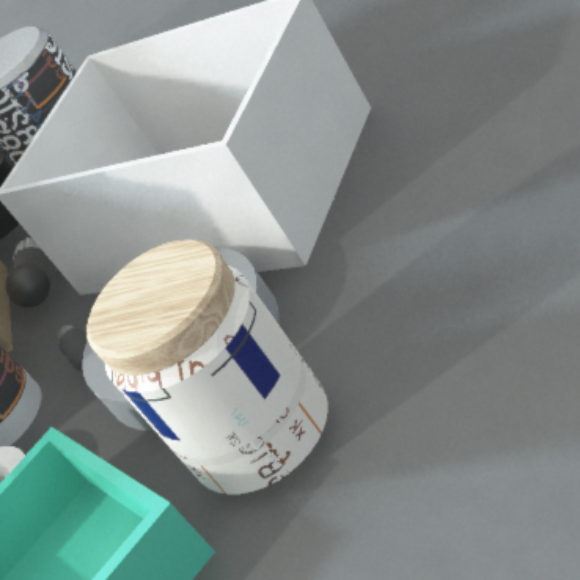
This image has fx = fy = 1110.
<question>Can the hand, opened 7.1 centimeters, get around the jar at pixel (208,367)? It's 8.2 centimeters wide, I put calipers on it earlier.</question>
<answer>no</answer>
